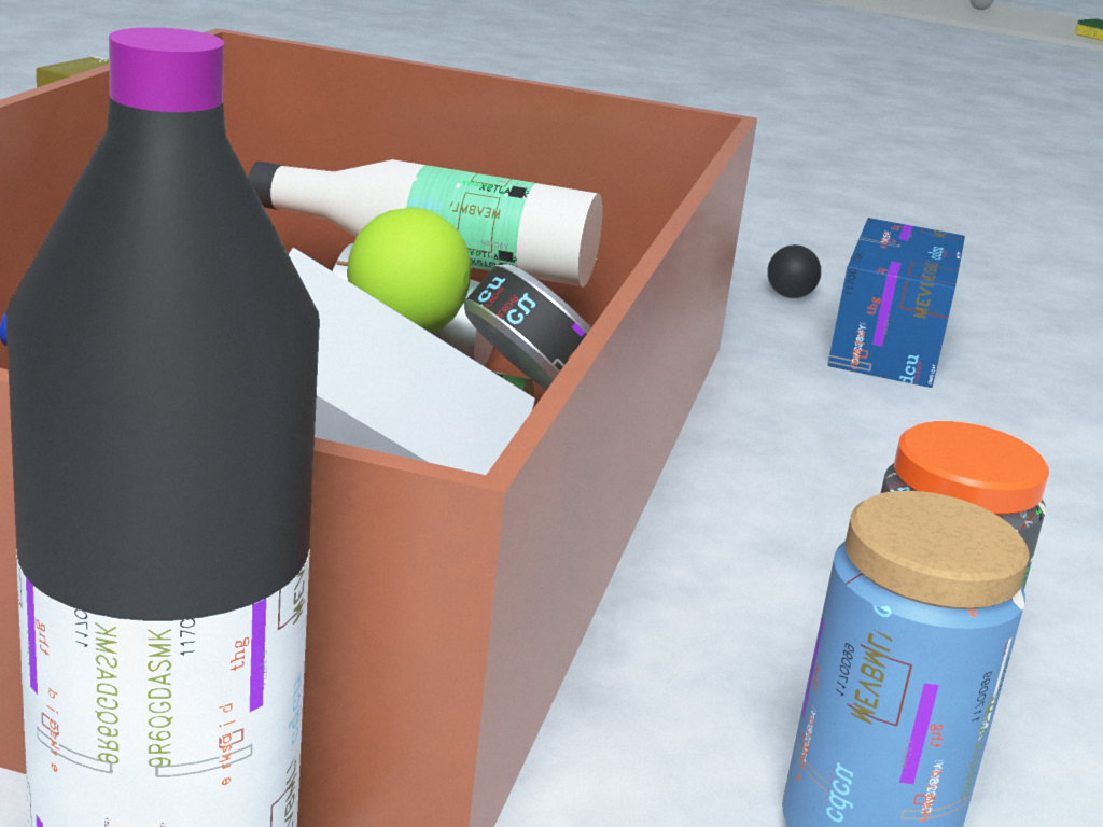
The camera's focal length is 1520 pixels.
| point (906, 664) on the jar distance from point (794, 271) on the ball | 0.674 metres. |
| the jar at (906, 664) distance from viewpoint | 0.549 metres. |
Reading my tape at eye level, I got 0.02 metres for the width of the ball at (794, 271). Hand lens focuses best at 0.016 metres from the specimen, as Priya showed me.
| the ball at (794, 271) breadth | 0.02 metres. |
